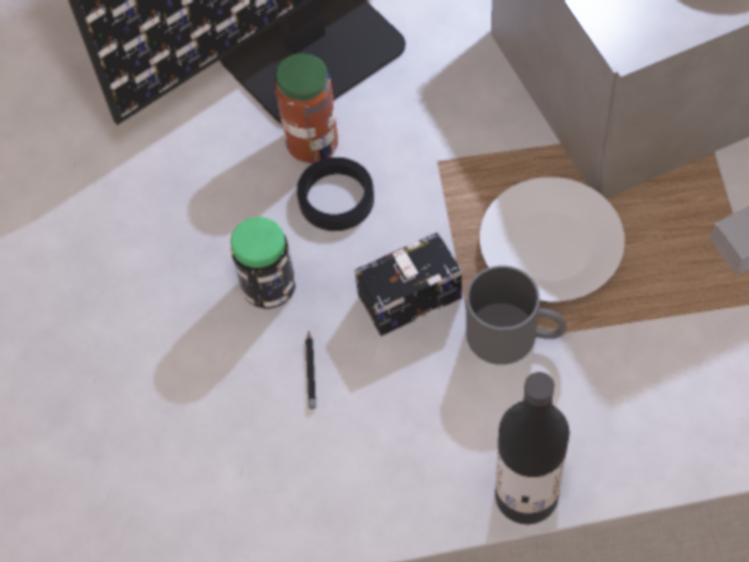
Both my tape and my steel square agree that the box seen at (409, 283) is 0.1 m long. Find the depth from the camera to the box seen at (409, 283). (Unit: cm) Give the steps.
Actual span ≈ 10.0 cm (given)
Opposite edges: (362, 305), (455, 262)
Span in pixels = sqrt((455 - 362)^2 + (305 - 262)^2) = 102 px
Focal length ≈ 1390 px
Depth = focal length * actual span / span in pixels = 1390 * 10.0 / 102 = 136.3 cm
